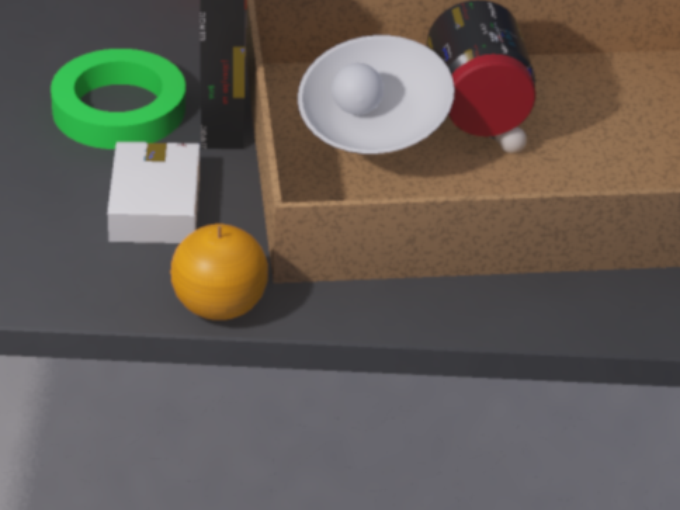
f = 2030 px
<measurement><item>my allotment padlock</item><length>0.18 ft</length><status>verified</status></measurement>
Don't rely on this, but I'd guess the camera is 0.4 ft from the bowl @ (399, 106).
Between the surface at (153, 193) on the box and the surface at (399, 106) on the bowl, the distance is 0.7 ft.
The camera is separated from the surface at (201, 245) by 4.9 ft.
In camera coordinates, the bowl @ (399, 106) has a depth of 5.5 ft.
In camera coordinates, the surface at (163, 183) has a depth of 5.3 ft.
